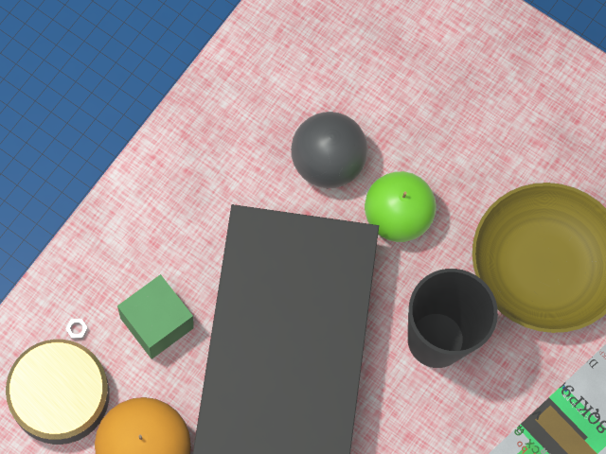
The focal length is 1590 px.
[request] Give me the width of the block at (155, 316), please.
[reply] 0.05 m
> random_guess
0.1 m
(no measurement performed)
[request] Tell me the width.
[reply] 0.05 m
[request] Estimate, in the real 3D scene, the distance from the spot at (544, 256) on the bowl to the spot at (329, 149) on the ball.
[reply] 0.21 m
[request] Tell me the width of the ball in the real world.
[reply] 0.06 m
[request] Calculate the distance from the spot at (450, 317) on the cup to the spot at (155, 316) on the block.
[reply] 0.25 m
